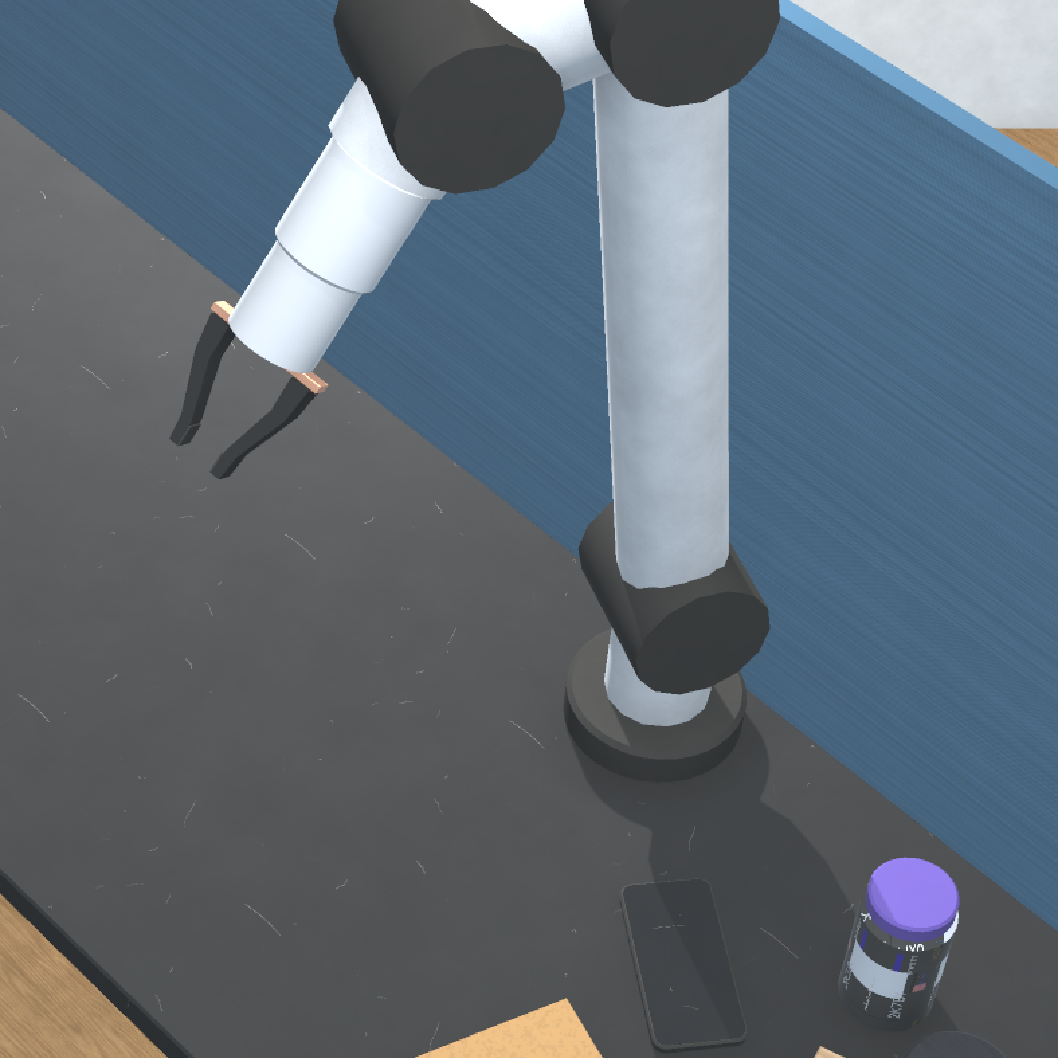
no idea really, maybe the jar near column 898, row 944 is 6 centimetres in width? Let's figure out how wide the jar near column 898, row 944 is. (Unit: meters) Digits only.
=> 0.07
